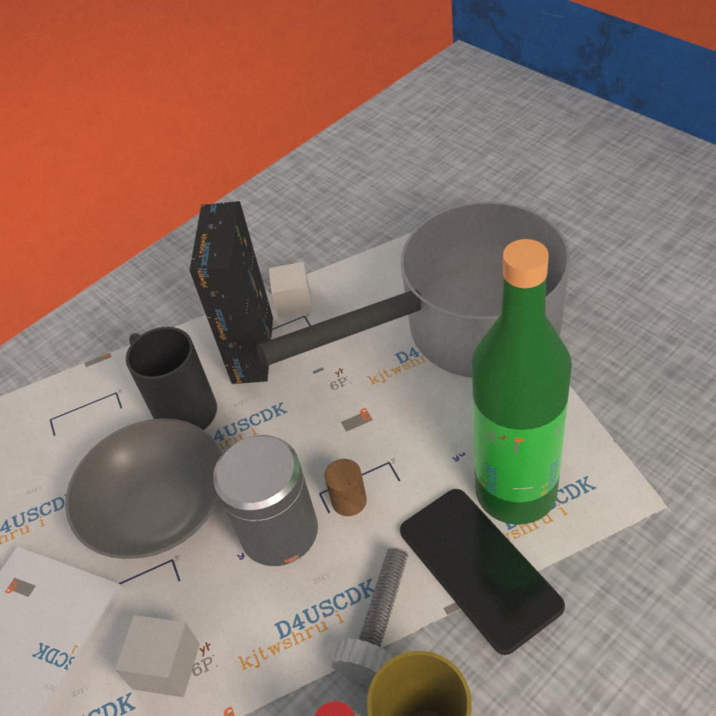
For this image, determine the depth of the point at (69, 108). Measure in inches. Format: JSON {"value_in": 97.5}
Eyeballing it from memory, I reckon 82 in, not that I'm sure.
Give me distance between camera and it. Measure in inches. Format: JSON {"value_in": 97.5}
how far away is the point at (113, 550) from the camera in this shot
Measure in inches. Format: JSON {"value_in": 31.3}
